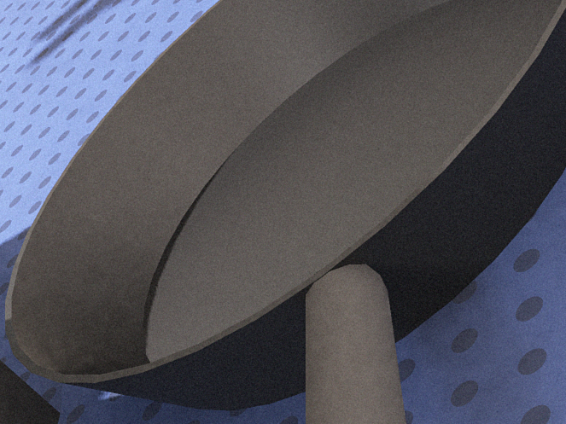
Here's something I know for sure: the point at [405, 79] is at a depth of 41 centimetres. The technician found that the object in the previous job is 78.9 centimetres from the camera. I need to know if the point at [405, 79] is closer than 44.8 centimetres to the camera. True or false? true
